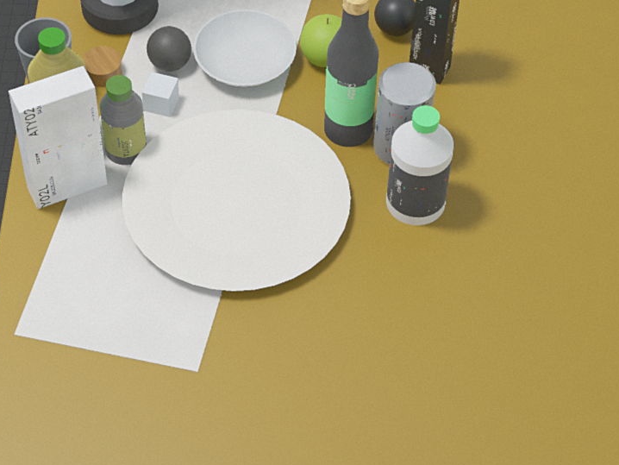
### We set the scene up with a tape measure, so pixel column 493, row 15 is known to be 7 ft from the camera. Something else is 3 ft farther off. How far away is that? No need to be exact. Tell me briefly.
That comes to 10 ft.

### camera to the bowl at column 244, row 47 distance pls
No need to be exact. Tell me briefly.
Depth: 7 ft.

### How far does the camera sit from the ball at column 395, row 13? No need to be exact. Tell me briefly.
That's 7 ft.

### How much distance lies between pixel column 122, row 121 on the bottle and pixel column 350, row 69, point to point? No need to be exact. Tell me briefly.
It comes to 1 ft.

